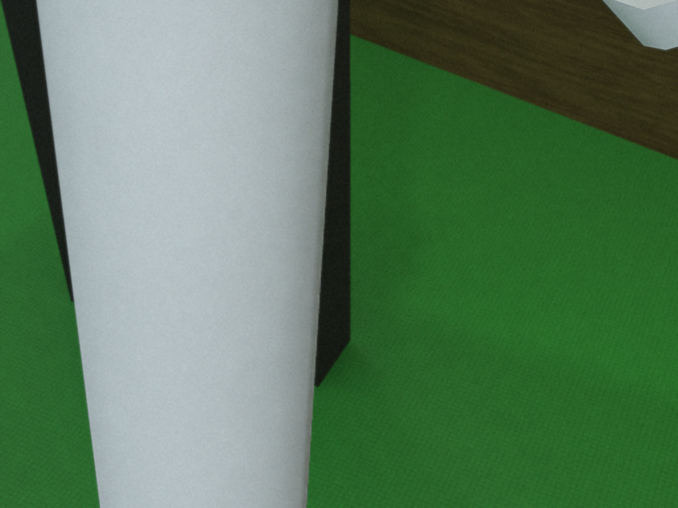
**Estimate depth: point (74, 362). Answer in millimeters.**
2150mm.

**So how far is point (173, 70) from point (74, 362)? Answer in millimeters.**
2056mm.

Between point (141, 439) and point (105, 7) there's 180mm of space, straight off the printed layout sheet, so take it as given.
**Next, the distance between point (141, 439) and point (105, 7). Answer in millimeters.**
180mm.

